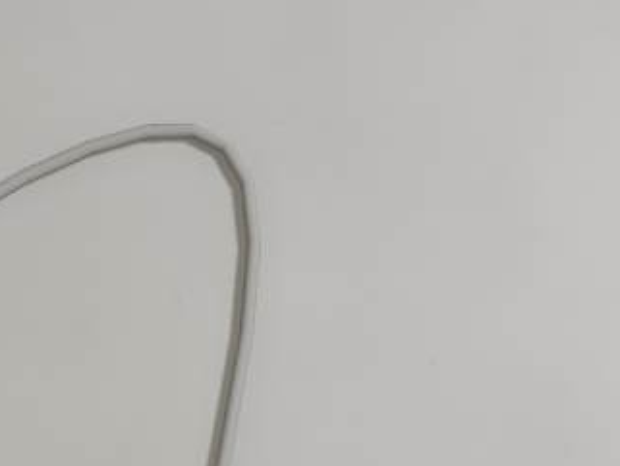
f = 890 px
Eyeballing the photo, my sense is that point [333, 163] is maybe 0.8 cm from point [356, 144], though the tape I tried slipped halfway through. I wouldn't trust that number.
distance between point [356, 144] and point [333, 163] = 0.7 cm
